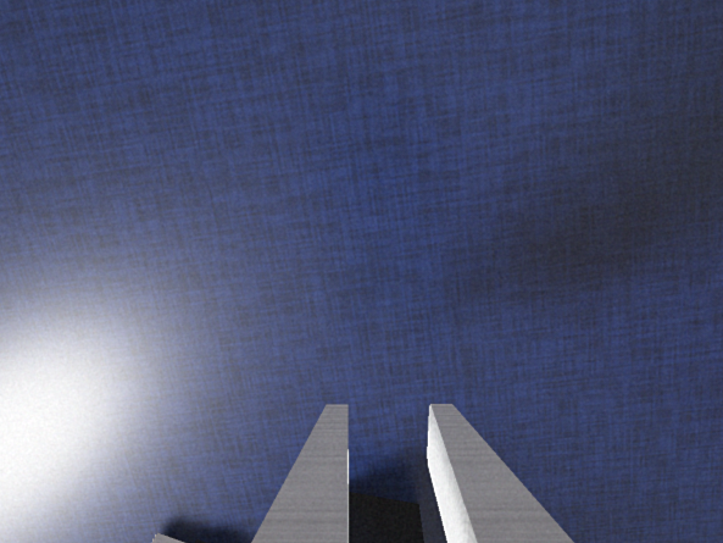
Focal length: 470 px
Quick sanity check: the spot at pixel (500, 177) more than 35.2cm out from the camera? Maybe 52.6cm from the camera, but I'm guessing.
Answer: No
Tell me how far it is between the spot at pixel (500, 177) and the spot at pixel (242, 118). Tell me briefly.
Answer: It comes to 8cm.
